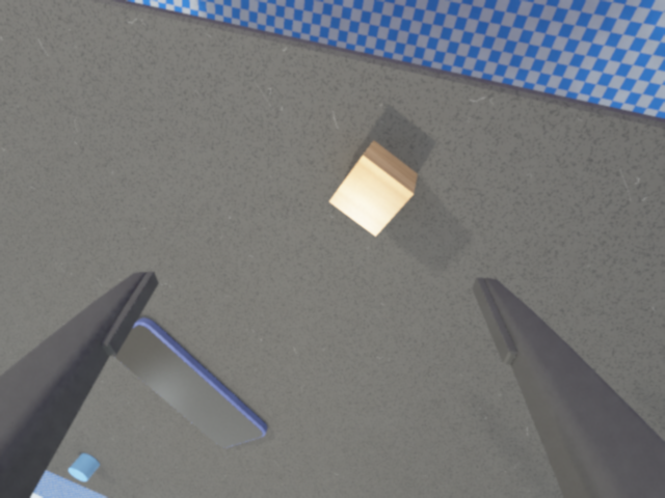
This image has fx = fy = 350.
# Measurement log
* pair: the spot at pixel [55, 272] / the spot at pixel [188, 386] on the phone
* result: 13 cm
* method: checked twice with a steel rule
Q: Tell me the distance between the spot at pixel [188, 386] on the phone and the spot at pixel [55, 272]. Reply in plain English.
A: Straight line: 13 cm.
